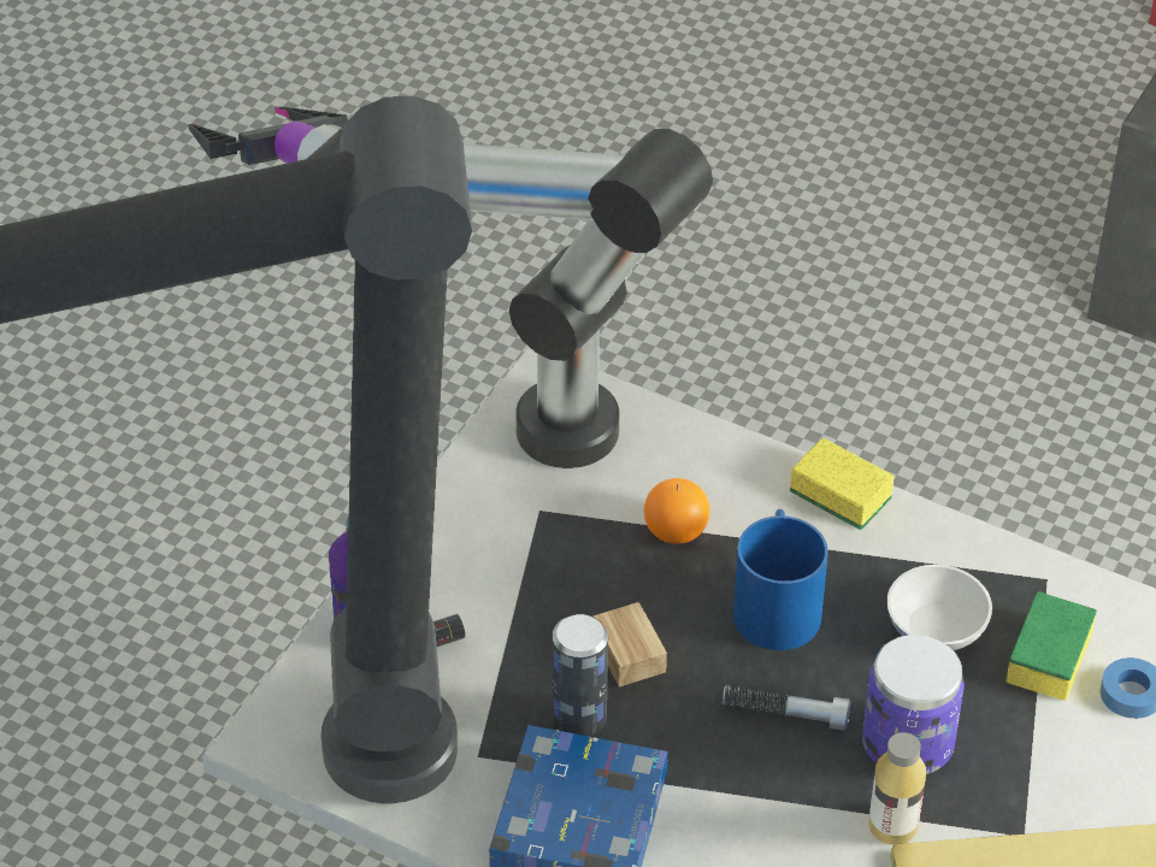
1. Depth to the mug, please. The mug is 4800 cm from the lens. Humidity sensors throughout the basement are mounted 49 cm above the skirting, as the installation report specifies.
4800 cm can't be right. It looks like about 289 cm.
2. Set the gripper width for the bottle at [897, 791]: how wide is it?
Probably around 5 cm.
